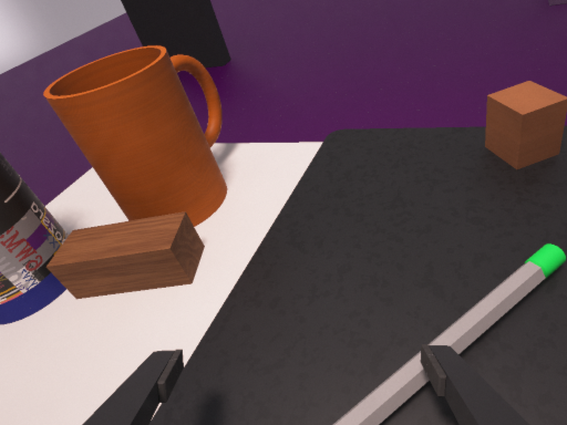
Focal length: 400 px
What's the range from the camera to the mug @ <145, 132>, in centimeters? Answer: About 22 cm.
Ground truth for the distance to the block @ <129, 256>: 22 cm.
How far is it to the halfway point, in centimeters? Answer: 11 cm.
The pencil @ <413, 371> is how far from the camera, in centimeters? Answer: About 15 cm.
